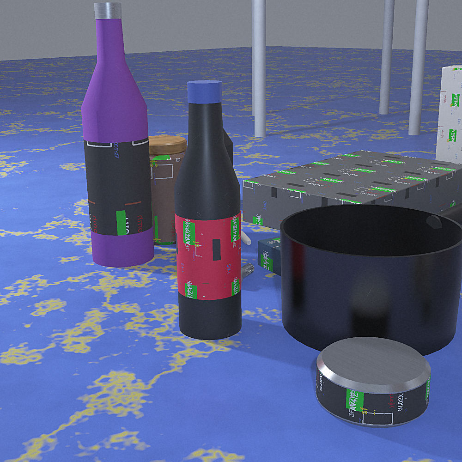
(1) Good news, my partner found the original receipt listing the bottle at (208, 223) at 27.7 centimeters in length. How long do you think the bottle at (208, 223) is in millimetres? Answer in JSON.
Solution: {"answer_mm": 277}
